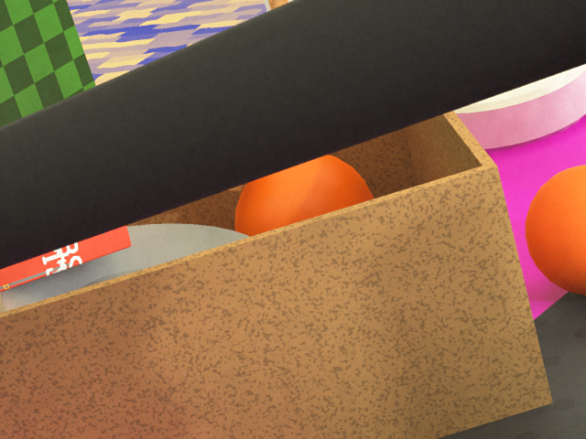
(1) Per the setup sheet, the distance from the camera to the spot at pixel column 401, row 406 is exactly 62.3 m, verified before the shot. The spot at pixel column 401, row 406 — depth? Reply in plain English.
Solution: It looks closer to 62.3cm, so I'd double-check that 62.3 m.
